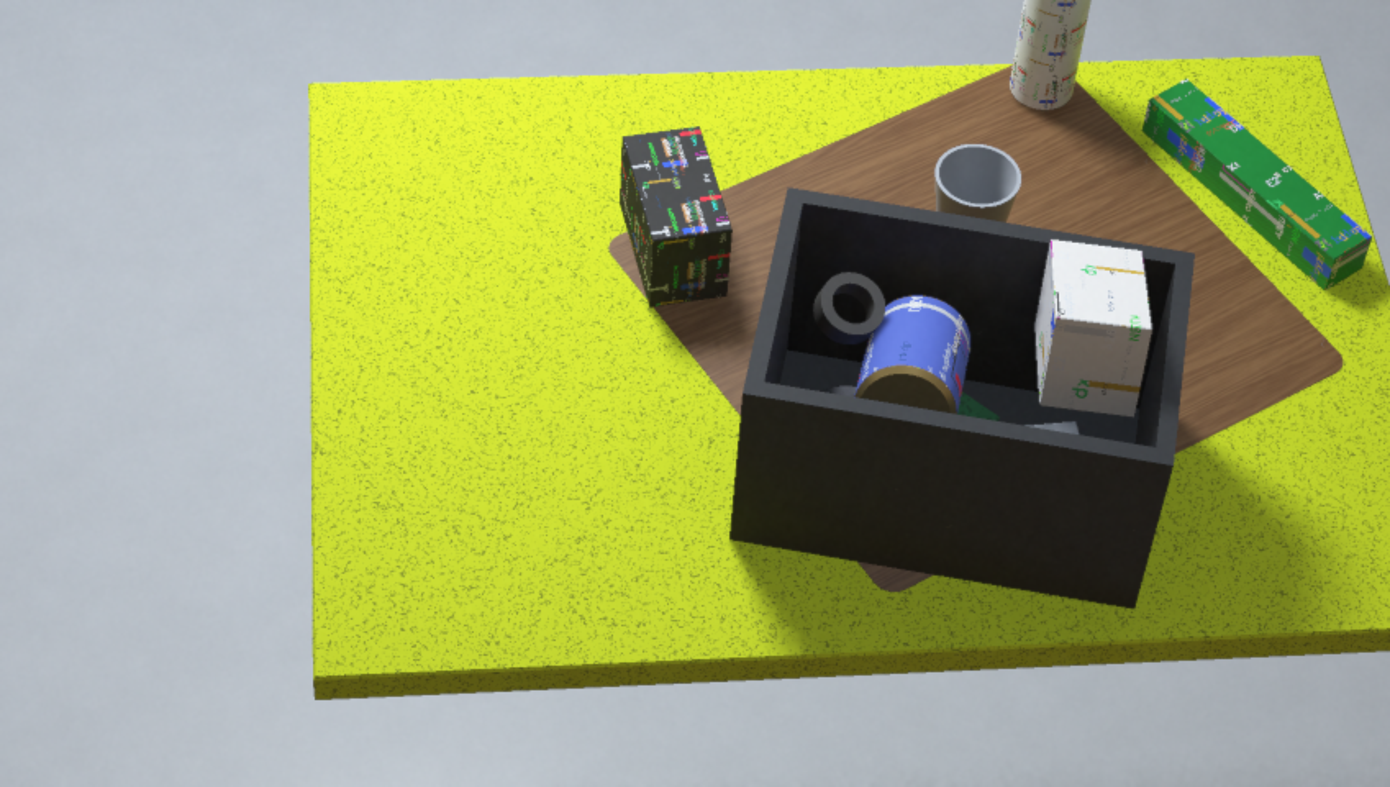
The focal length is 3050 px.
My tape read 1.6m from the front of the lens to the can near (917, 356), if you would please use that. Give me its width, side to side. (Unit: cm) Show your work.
Depth = 160.0 cm, as given
Edge pixels: (870, 342), (966, 361)
Size in pixels = sqrt((966 - 870)^2 + (361 - 342)^2) = 98 px
Real size = depth * size in pixels / focal length = 160.0 * 98 / 3050 = 5.1 cm
